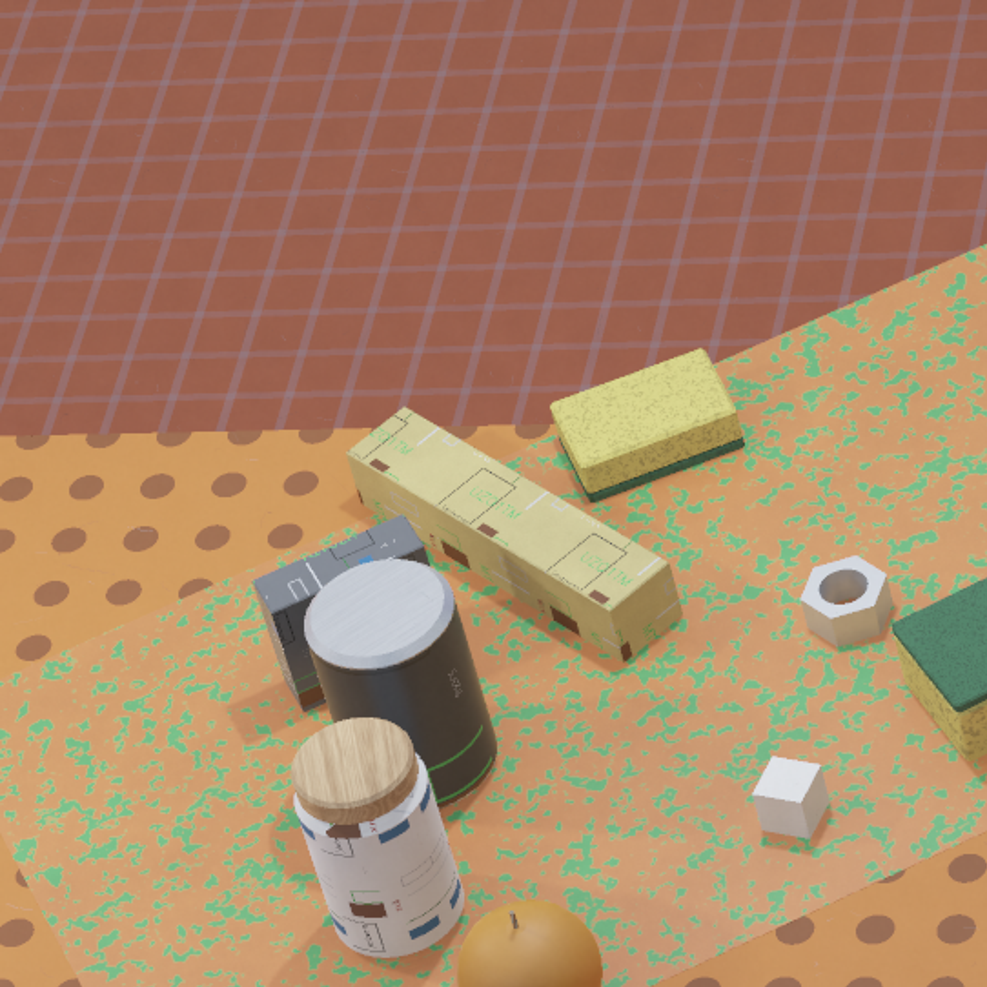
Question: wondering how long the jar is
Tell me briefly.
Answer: Approximately 0.12 m.

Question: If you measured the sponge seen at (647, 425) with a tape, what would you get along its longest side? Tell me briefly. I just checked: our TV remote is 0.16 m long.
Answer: Somewhere around 0.09 m.

